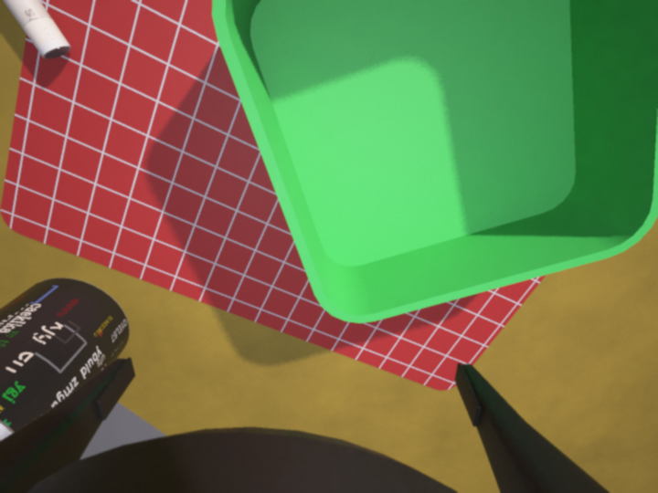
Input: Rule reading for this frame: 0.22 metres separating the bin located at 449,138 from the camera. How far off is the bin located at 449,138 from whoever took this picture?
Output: 0.22 metres
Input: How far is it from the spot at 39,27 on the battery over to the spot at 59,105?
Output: Approx. 0.04 metres
